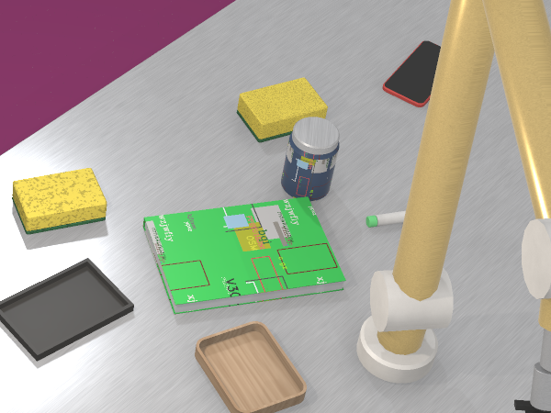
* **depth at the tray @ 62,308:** 2.11 metres
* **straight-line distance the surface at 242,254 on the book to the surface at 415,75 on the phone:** 0.5 metres
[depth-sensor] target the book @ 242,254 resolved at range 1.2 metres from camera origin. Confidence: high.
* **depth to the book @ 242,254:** 1.2 metres
